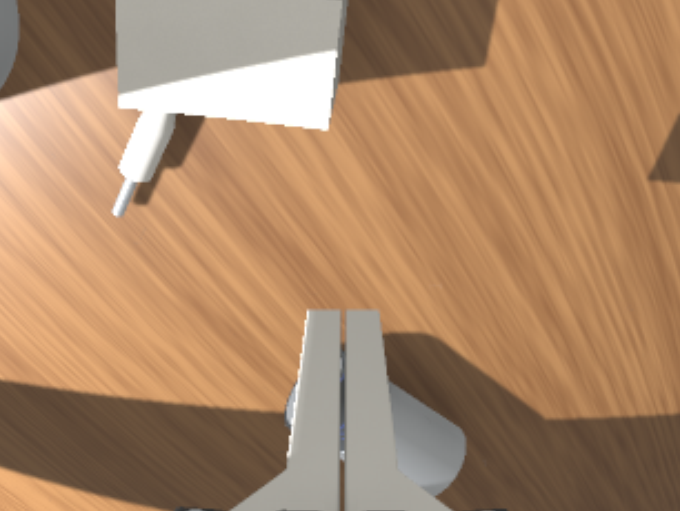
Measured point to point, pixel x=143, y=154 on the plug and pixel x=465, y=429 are 16.4 centimeters apart.
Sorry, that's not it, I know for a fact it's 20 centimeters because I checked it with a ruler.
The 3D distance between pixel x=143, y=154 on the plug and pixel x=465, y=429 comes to 20 centimeters.
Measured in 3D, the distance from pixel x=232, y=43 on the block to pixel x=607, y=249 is 16.2 centimeters.
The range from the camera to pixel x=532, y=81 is 19.1 centimeters.
